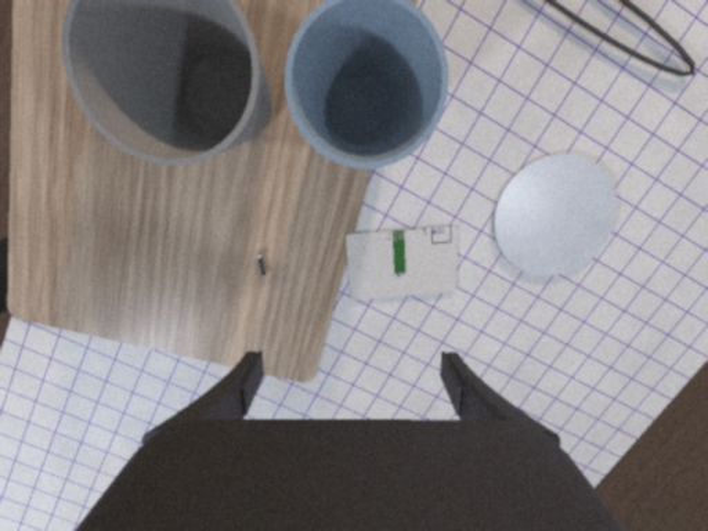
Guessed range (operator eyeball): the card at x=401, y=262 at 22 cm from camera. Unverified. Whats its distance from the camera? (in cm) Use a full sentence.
Relative to the camera, the card at x=401, y=262 sits at a depth of 29 cm.

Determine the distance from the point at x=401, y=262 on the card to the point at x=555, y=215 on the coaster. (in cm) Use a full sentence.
Going straight from the point at x=401, y=262 on the card to the point at x=555, y=215 on the coaster covers 12 cm.

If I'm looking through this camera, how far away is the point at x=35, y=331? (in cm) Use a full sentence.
The point at x=35, y=331 has a depth from the camera of 31 cm.

